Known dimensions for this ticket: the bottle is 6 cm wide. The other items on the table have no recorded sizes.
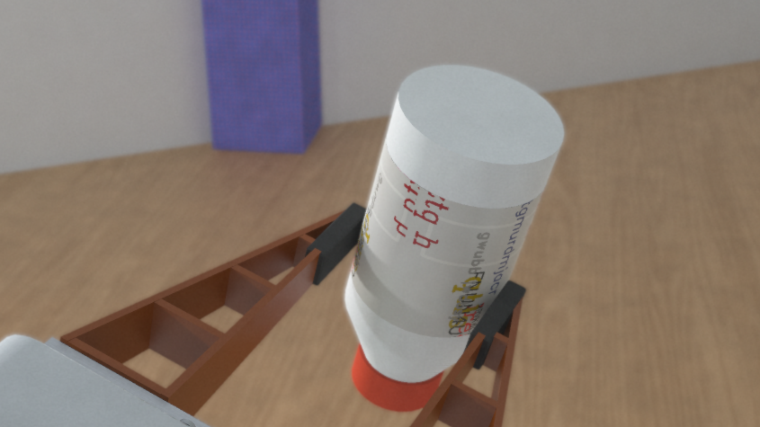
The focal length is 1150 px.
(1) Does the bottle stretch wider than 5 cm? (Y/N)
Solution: Y
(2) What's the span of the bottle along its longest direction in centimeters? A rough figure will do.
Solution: 15
